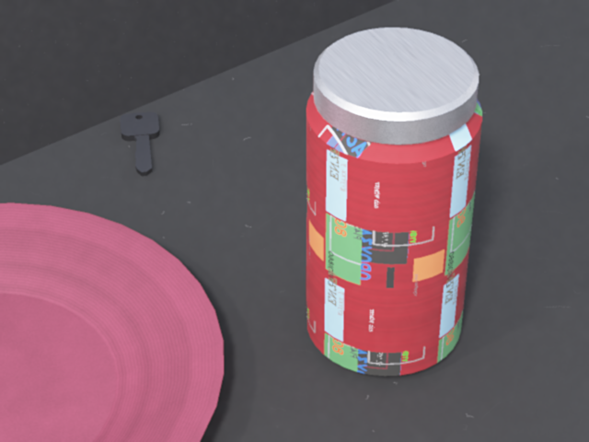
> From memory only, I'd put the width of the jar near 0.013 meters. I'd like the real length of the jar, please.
Around 0.149 meters
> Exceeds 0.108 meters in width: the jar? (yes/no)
No
